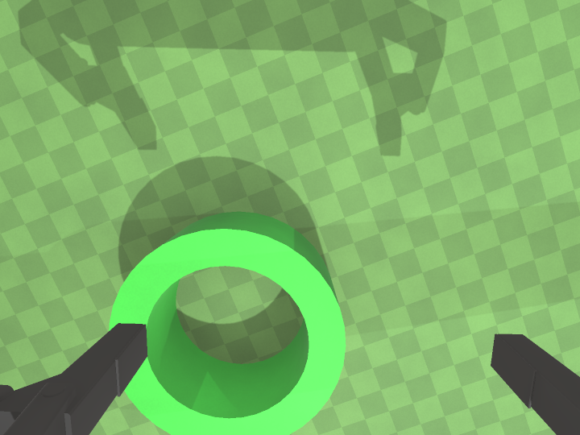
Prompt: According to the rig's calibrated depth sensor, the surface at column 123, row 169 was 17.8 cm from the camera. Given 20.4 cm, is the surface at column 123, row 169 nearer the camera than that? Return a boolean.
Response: true

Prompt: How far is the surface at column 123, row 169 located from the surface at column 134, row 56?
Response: roughly 5 cm

